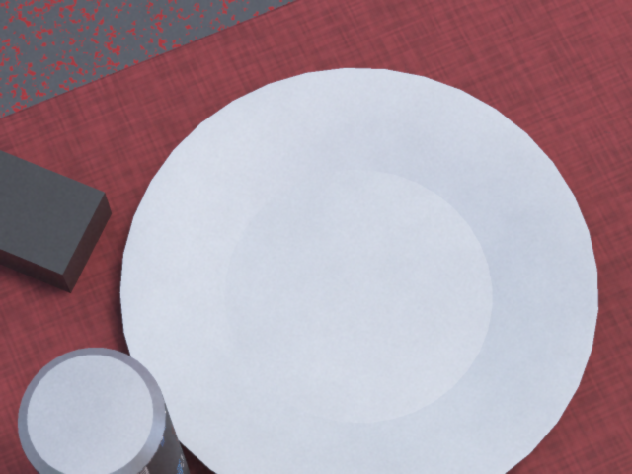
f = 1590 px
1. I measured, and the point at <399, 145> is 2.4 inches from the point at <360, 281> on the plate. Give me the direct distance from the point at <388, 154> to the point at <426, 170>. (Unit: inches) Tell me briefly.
I get 0.7 inches.
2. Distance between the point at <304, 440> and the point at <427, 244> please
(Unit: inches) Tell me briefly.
I get 3.8 inches.
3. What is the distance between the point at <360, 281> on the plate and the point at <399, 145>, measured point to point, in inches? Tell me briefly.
I get 2.4 inches.
